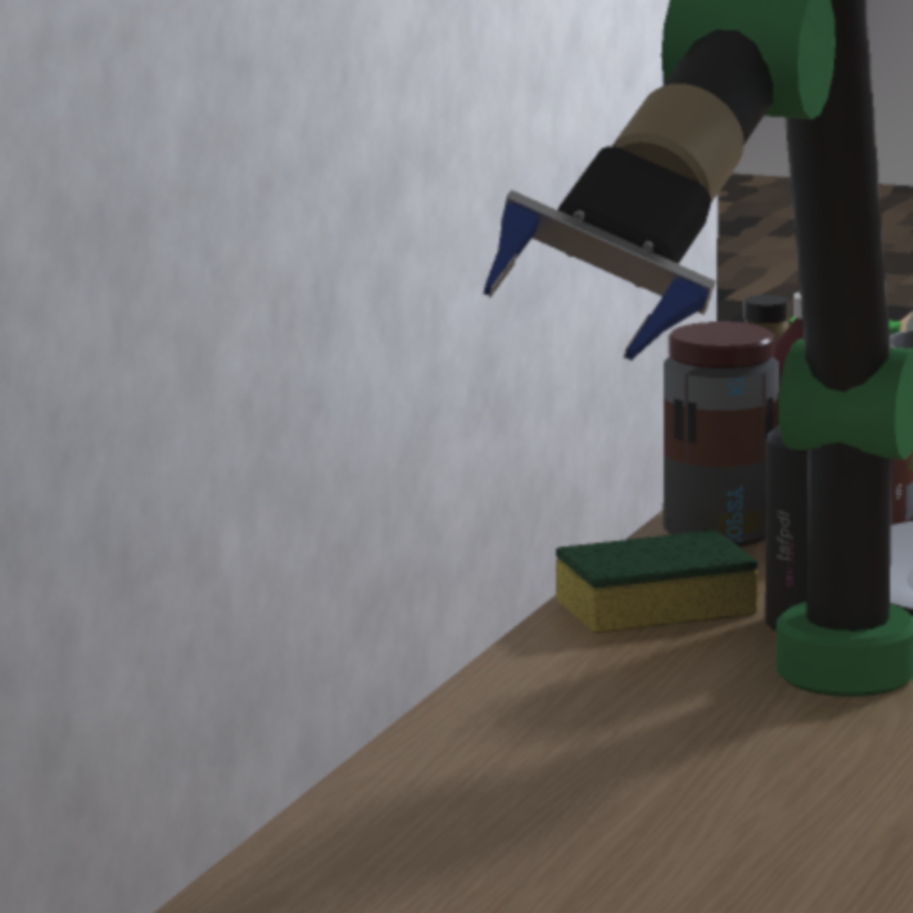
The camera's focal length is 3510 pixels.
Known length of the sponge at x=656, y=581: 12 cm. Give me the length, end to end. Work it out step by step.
Physical span = 12.0 cm (from the question)
No estimate is needed, so the answer is 12.0 cm.
